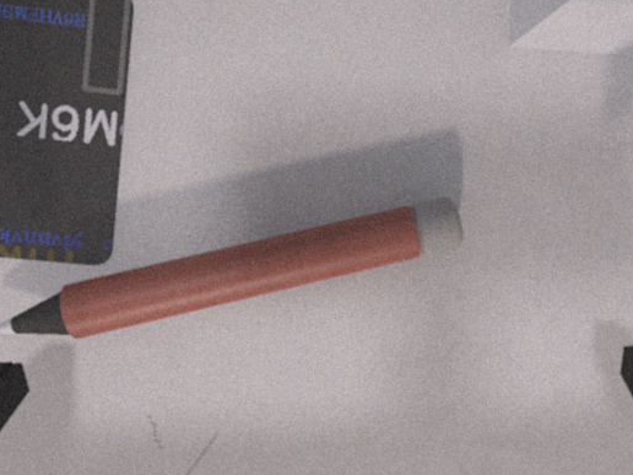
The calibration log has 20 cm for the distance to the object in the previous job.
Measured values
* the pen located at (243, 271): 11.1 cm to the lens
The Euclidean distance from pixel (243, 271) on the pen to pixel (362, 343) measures 2.5 cm.
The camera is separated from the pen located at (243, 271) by 11.1 cm.
